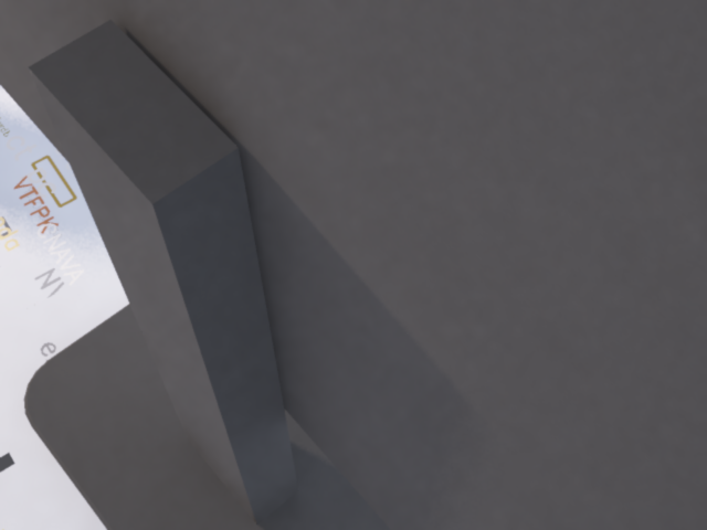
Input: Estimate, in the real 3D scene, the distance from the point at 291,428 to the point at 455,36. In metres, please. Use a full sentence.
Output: The direct distance between the point at 291,428 and the point at 455,36 works out to 0.37 m.
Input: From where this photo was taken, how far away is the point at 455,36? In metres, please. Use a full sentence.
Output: The point at 455,36 sits 0.139 m from the camera.
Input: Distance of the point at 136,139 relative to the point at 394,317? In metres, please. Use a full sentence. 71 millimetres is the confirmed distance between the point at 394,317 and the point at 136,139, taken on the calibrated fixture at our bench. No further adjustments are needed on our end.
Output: The straight-line distance between the point at 394,317 and the point at 136,139 is 0.071 m.
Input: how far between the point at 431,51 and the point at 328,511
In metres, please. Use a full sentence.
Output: The segment joining the point at 431,51 and the point at 328,511 has a length of 0.33 m.
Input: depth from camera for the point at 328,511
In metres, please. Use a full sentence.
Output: Relative to the camera, the point at 328,511 sits at a depth of 0.436 m.
